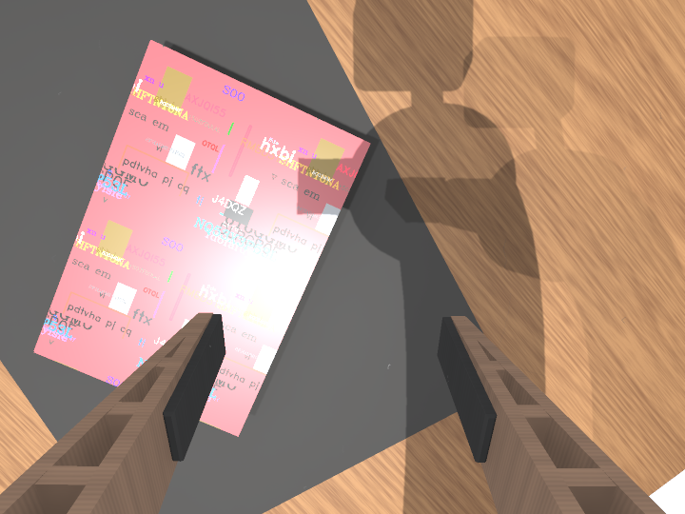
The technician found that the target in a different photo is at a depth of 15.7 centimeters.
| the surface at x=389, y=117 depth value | 27.5 centimeters |
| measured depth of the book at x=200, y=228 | 26 centimeters |
